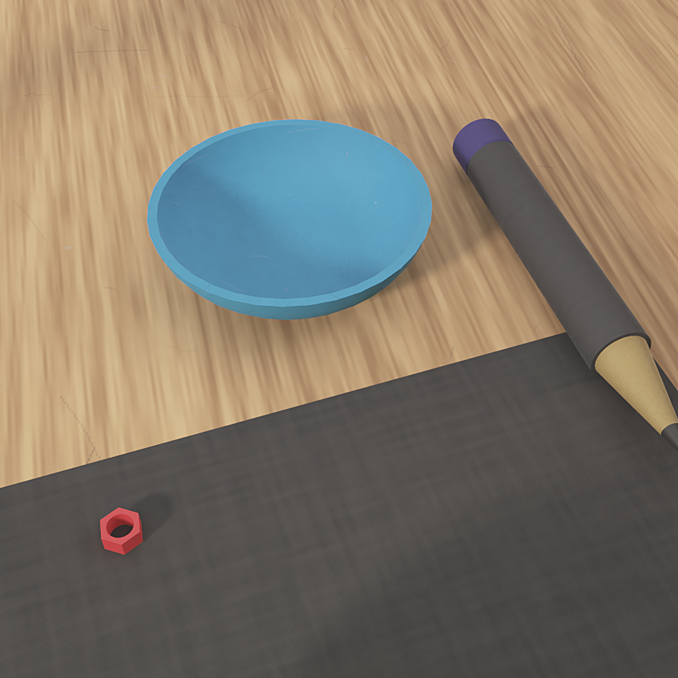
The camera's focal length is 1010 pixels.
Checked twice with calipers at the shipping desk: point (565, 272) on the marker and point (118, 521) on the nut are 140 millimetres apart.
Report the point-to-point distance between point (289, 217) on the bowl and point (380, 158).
35 millimetres
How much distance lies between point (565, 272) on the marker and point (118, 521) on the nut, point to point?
140 millimetres
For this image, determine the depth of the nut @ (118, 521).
251 millimetres
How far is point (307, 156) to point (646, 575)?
168 millimetres
